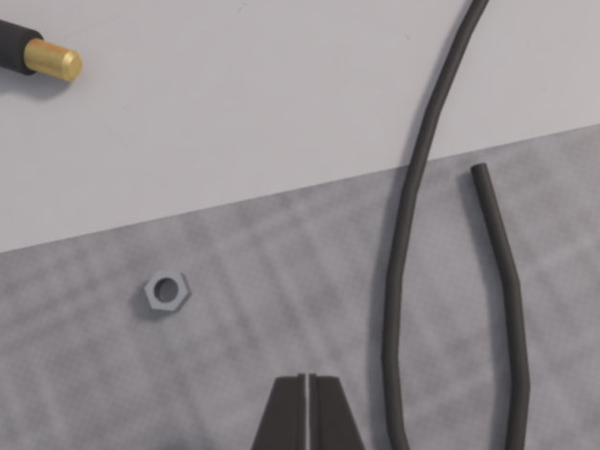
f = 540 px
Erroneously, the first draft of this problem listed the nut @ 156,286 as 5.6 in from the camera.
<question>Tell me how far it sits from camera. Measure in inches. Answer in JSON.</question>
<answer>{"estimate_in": 5.4}</answer>
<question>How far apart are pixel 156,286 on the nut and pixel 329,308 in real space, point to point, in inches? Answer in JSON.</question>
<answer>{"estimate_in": 1.7}</answer>
